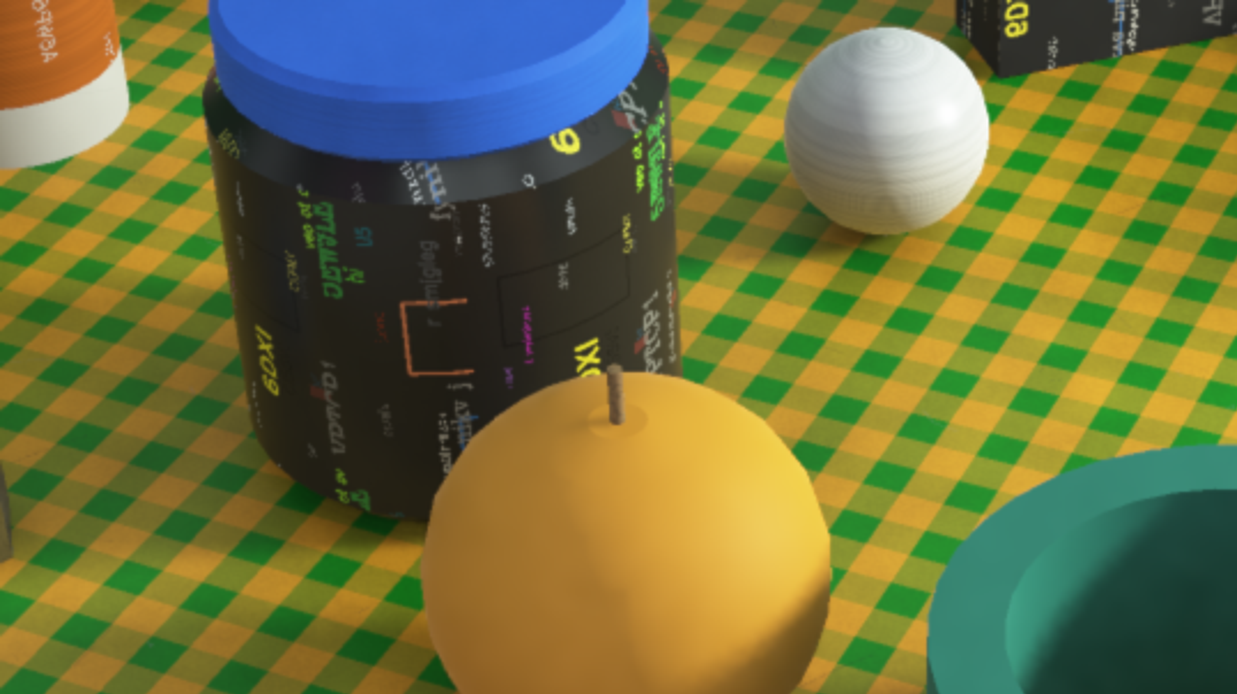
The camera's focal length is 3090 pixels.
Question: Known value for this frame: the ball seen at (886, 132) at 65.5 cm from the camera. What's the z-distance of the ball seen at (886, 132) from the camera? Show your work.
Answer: Depth = 65.5 cm (from the question)
So the depth is 65.5 cm.
